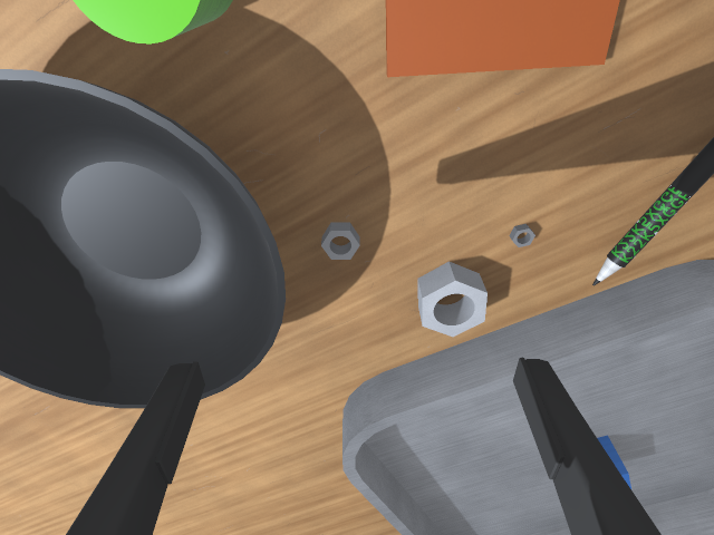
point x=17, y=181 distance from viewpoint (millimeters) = 190
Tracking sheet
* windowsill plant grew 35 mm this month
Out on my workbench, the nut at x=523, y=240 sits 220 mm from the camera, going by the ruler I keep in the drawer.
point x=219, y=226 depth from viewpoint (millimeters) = 210
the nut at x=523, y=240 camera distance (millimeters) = 220
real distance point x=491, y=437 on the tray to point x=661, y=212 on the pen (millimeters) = 183
